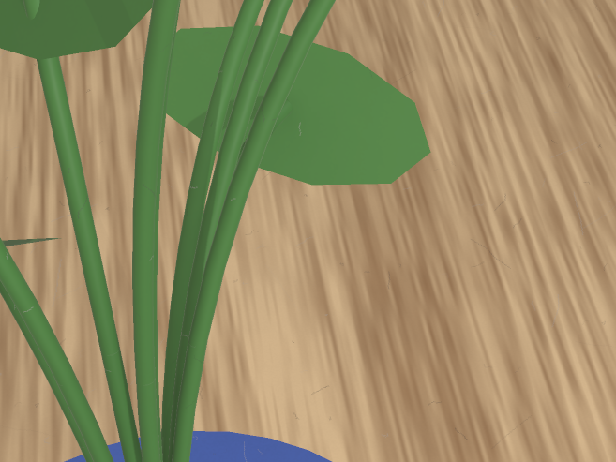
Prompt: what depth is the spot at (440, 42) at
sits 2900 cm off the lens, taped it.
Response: It looks closer to 77.7 cm, so I'd double-check that 2900 cm.

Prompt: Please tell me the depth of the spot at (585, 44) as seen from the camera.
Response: About 77 cm.

